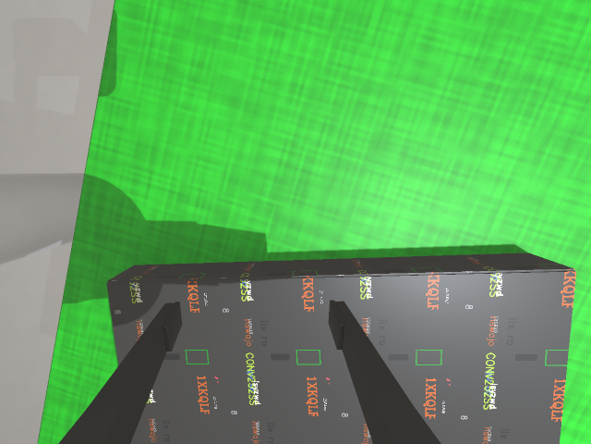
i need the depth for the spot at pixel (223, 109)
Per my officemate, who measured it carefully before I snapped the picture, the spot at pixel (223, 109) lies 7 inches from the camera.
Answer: 7 inches
